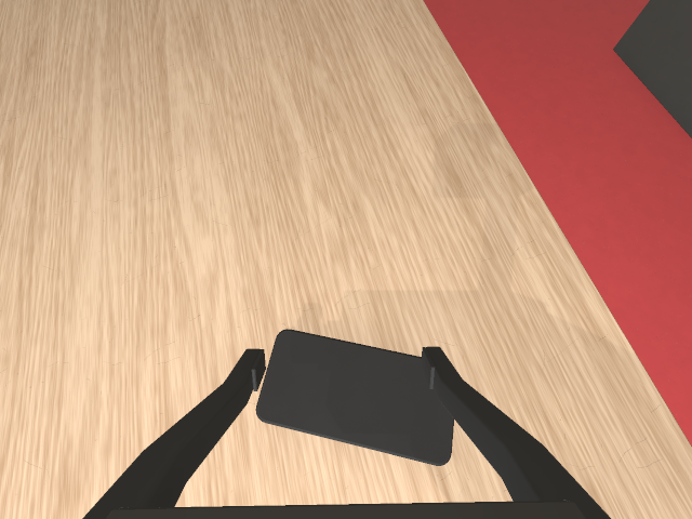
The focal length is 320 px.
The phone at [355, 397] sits 9 in from the camera.
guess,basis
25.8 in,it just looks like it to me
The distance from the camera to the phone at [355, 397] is 9 in.
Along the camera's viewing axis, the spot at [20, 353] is 10.3 in out.
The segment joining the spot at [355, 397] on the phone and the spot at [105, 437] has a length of 7.4 in.
